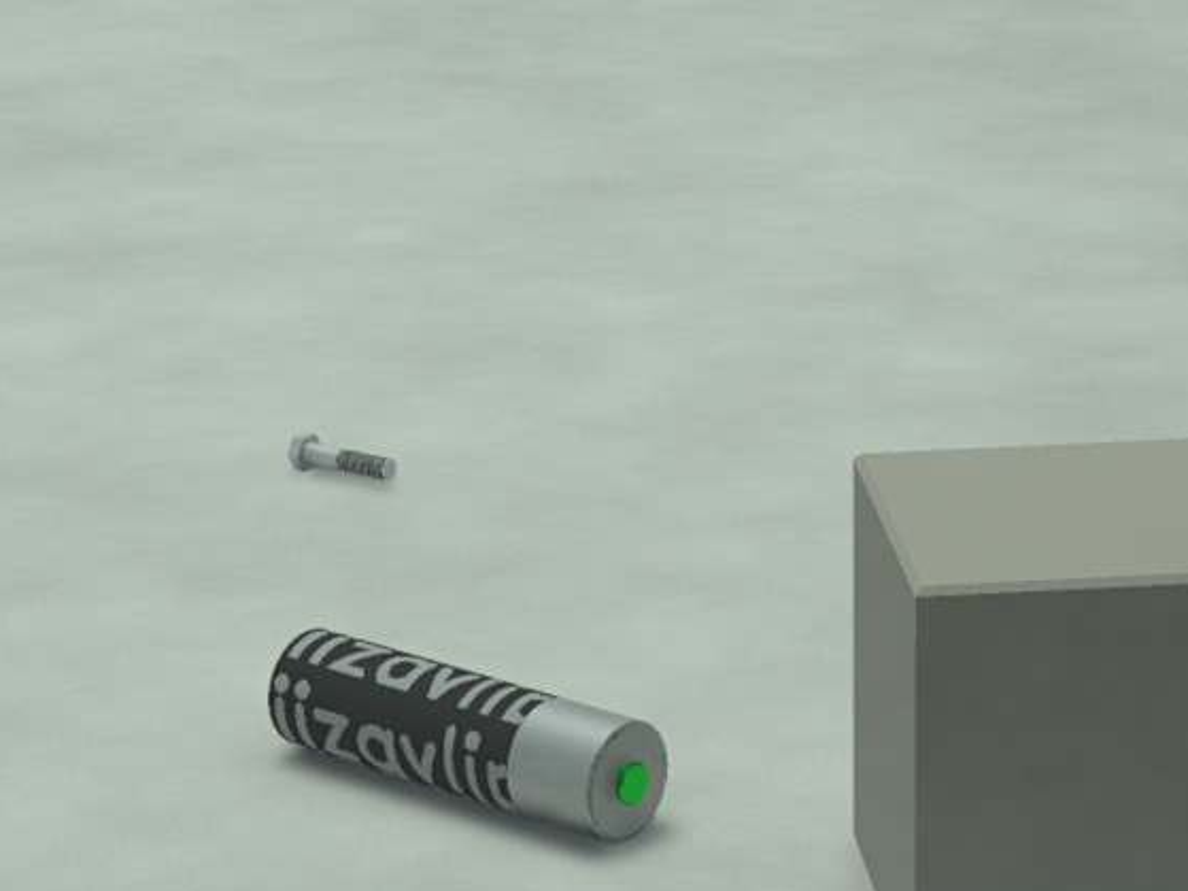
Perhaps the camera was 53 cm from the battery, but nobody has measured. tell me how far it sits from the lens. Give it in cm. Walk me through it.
True size ≈ 1.8 cm
Endpoints: (450, 791), (484, 677)
Apparent size = √((484 − 450)² + (791 − 677)²) = 119 px
Focal length ≈ 4820 px
Distance from the camera = focal length × true size ÷ apparent size = 4820 × 1.8 ÷ 119 = 72.9 cm
